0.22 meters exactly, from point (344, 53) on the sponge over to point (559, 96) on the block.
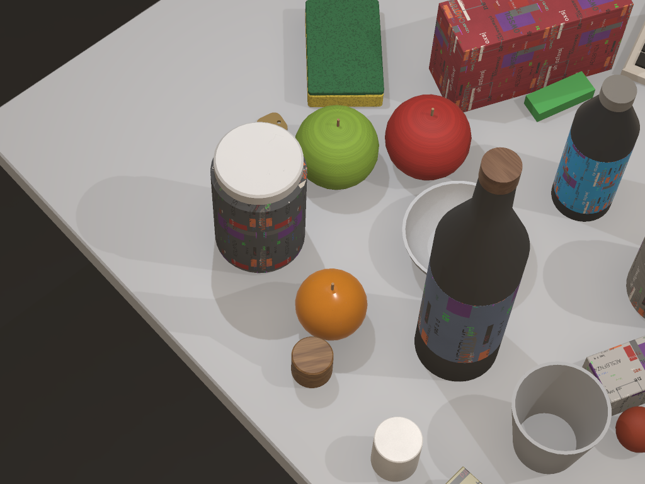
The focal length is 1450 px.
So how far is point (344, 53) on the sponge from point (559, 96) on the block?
0.22 meters.
